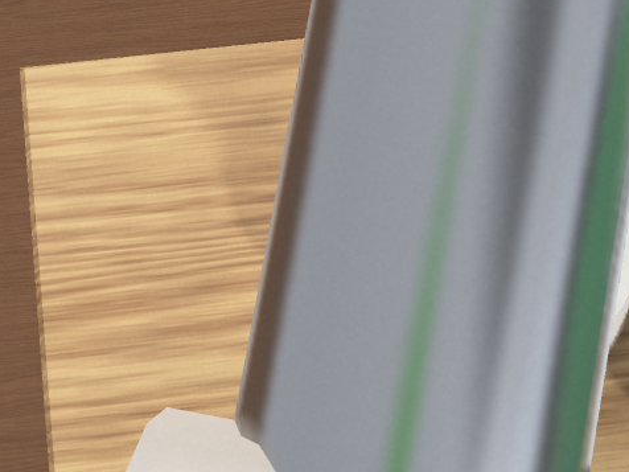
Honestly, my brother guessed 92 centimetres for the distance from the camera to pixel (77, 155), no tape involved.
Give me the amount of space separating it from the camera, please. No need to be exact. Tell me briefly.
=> Roughly 82 centimetres.
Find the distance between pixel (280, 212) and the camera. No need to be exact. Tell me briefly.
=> Close to 37 centimetres.
